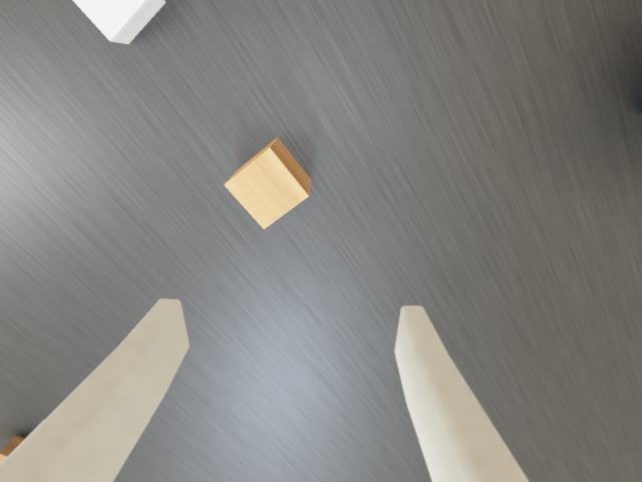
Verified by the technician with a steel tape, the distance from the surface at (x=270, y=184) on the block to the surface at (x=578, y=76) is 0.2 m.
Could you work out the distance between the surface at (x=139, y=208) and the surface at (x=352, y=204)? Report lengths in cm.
15.5
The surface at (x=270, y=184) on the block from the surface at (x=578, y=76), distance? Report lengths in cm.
20
